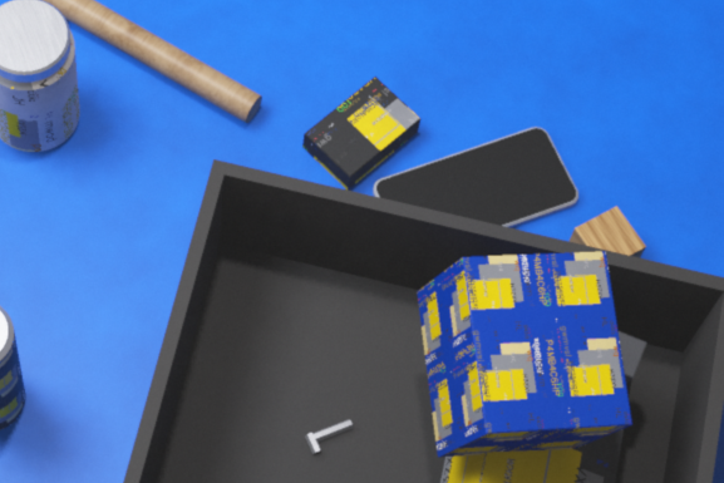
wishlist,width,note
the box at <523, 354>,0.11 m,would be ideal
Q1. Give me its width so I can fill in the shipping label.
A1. I'd say 0.13 m.

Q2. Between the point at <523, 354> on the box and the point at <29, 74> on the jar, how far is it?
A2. approx 0.42 m

